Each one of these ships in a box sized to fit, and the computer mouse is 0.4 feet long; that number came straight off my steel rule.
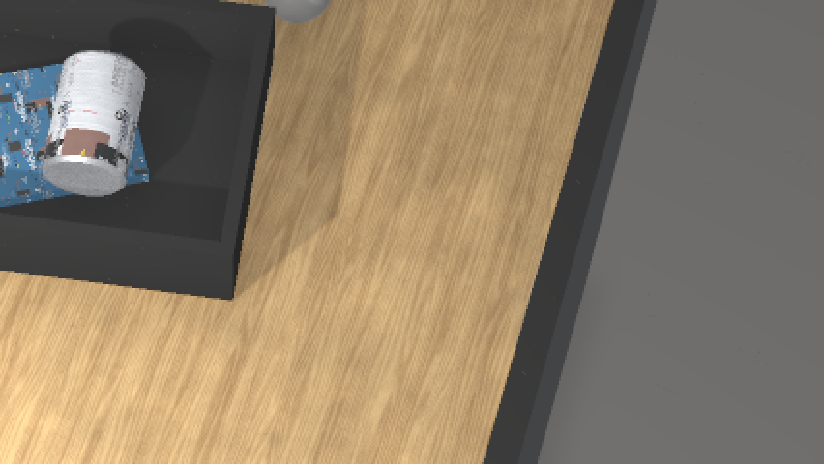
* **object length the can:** 0.4 feet
